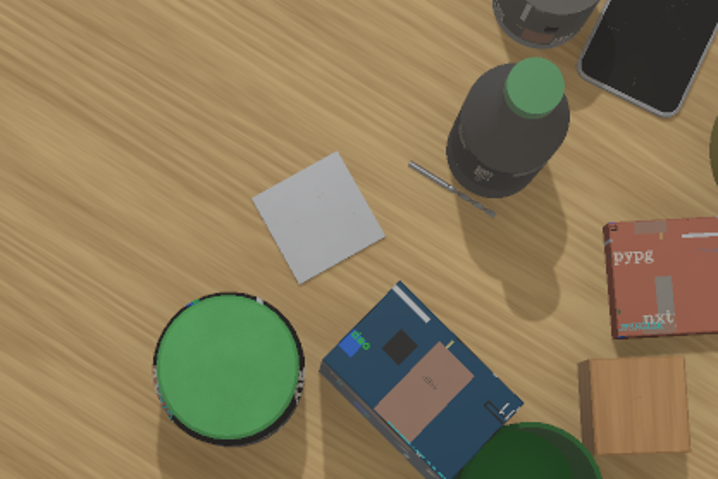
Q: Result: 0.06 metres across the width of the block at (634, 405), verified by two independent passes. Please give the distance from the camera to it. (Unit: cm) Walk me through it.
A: Physical size = 6.0 cm (given)
Endpoints: (581, 408), (687, 403)
Size in pixels = √((687 − 581)² + (408 − 403)²) = 106 px
Focal length ≈ 2090 px
Depth = focal length × physical size / size in pixels = 2090 × 6.0 / 106 = 118.3 cm
